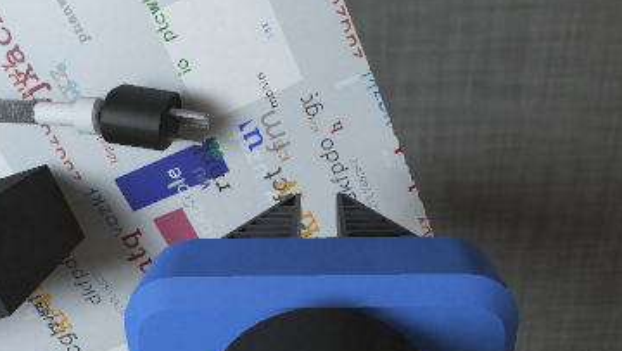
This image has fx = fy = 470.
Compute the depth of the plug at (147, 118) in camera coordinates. 20.6 cm.
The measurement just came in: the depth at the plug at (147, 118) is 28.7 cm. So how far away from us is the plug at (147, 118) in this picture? 28.7 cm.
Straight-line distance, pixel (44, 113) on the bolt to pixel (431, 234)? 29.4 cm.
